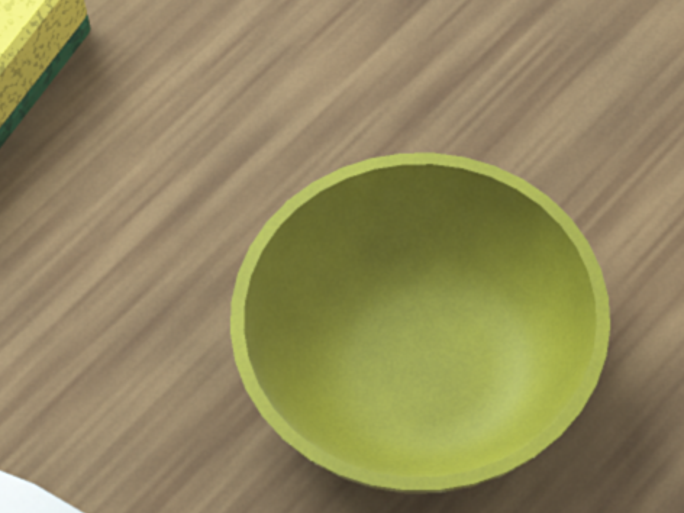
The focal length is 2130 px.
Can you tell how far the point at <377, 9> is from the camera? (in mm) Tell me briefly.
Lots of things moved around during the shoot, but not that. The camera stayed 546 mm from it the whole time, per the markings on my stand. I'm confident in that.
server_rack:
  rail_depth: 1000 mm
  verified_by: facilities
546 mm from the camera.
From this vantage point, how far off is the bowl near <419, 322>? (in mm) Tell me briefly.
It's 497 mm away.
